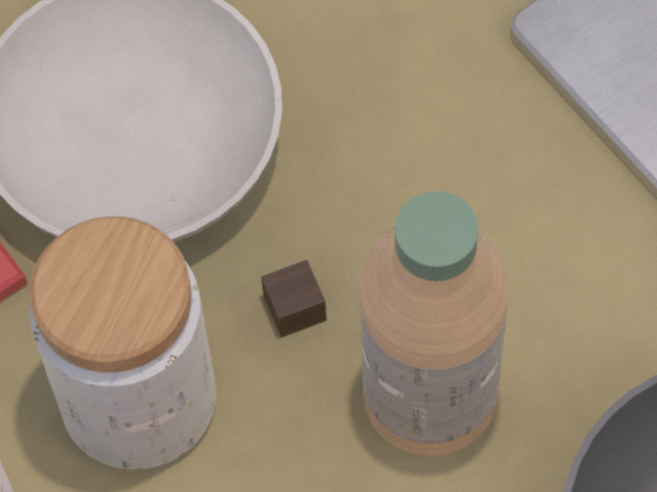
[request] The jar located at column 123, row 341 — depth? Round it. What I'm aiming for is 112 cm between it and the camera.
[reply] 89 cm, roughly.
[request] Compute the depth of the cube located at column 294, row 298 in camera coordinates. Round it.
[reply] The depth is 100 cm.
